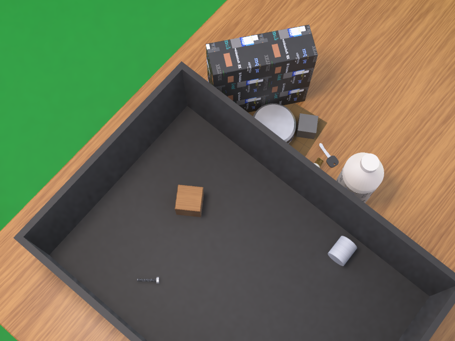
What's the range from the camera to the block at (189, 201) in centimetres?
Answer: 123.3
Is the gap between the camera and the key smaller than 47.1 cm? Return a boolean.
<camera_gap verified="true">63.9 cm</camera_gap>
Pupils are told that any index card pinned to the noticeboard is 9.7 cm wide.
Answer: false
